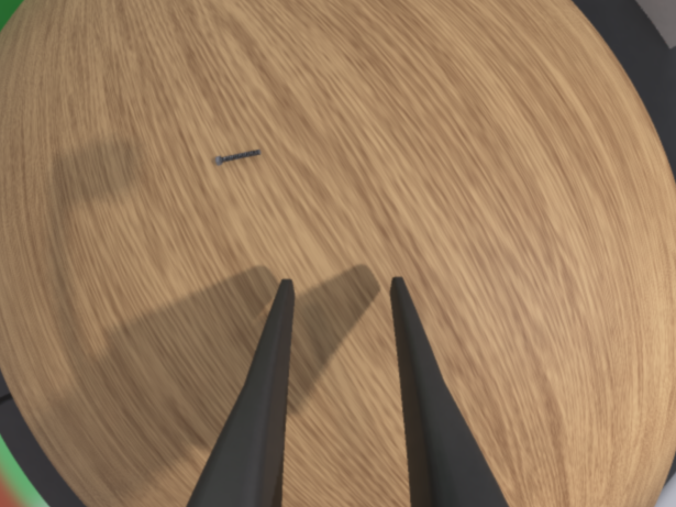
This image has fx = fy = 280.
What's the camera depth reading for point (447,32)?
Roughly 0.127 meters.
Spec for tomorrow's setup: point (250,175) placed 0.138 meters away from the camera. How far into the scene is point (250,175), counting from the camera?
It's about 0.133 meters away.
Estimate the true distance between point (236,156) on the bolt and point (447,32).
I get 0.146 meters.
